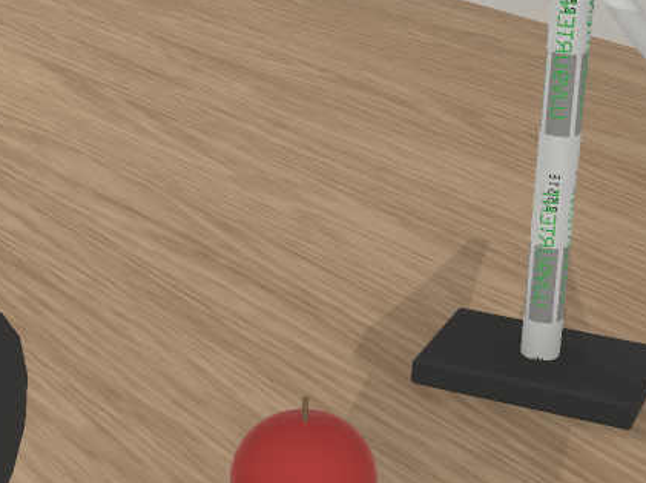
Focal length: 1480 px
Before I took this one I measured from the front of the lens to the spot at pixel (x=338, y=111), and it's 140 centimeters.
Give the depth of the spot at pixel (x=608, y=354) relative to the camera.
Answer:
89 centimeters
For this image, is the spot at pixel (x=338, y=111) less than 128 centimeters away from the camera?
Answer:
No
